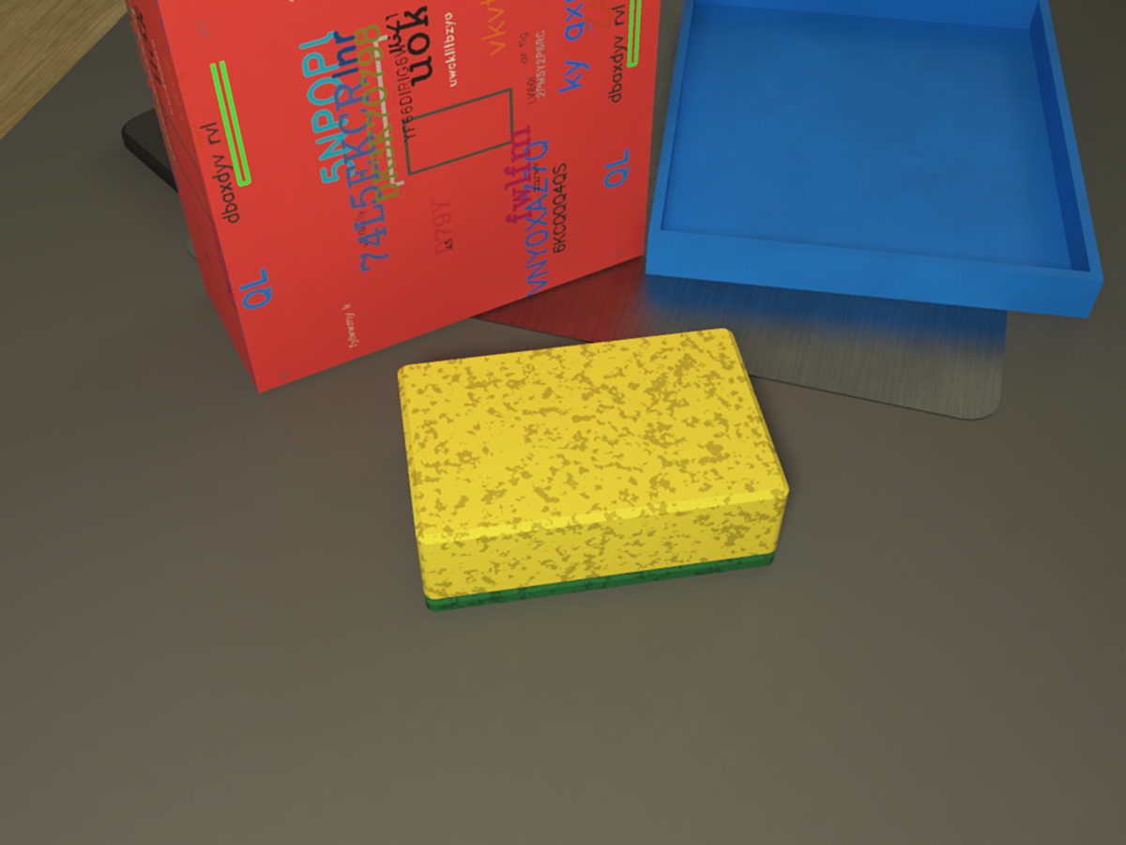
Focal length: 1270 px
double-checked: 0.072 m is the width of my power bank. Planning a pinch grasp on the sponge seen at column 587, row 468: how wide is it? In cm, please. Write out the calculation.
Depth: about 38.0 cm
Opposite edges: (411, 489), (771, 441)
Size in the image = sqrt((771 - 411)^2 + (489 - 441)^2) = 363 px
True size = depth * size in the image / focal length = 38.0 * 363 / 1270 = 10.9 cm
